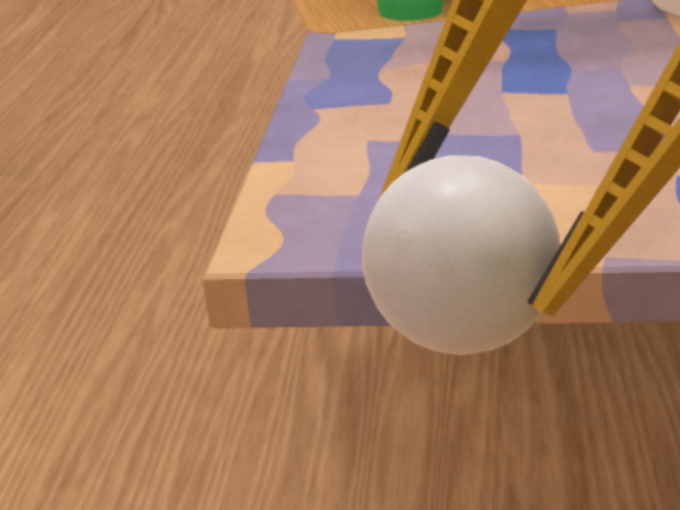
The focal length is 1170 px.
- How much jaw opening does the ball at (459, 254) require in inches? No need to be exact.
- around 2 inches
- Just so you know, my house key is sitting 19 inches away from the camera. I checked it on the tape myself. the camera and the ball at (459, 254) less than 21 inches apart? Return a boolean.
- true
